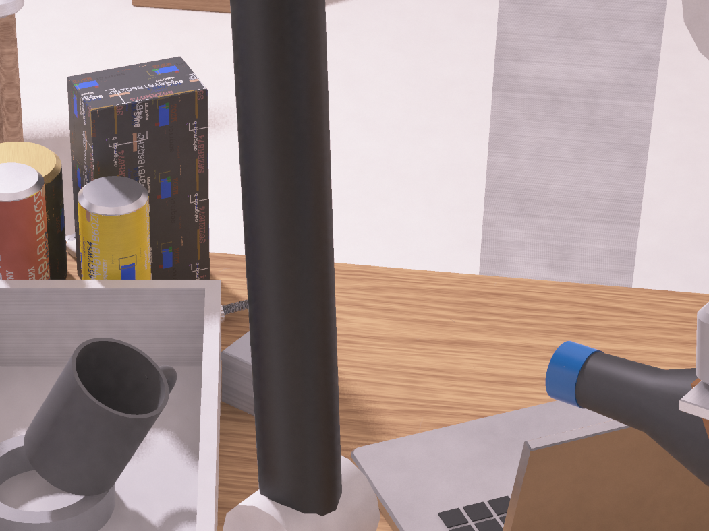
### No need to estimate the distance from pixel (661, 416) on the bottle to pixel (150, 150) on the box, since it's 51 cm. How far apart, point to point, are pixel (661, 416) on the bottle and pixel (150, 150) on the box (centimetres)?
51 cm

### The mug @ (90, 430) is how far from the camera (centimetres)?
~100 cm

